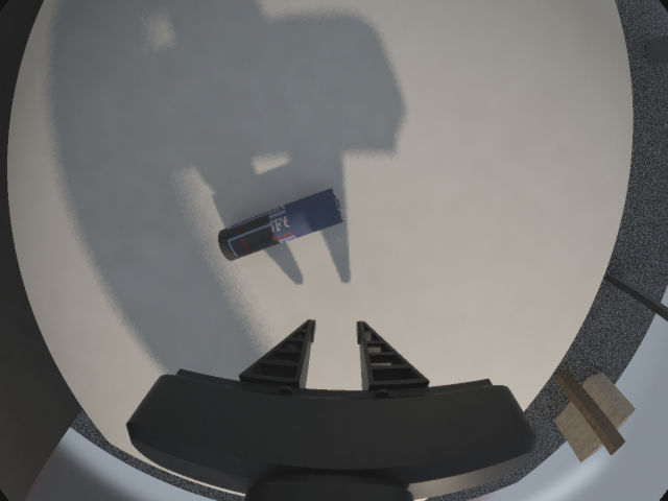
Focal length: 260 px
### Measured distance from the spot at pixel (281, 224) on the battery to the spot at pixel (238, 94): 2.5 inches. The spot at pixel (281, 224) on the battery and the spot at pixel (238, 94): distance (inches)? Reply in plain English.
It comes to 2.5 inches.

